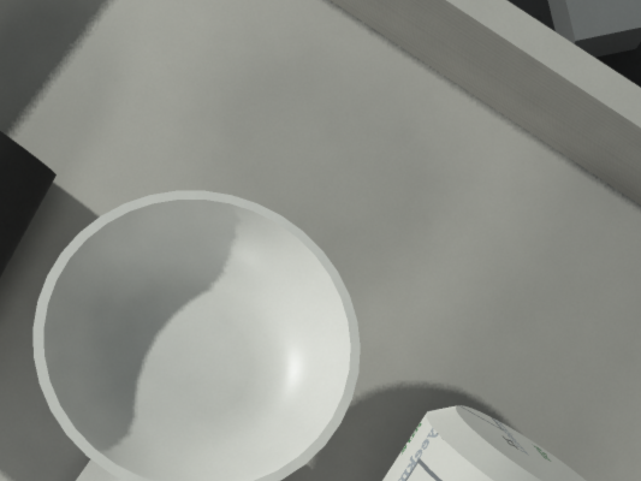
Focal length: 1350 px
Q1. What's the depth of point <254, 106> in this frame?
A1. 49 centimeters

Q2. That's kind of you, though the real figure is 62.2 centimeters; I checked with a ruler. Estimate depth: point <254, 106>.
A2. 62.2 centimeters

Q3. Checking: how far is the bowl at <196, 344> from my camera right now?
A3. 53.2 centimeters

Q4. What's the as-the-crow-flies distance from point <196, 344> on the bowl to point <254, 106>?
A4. 13.8 centimeters

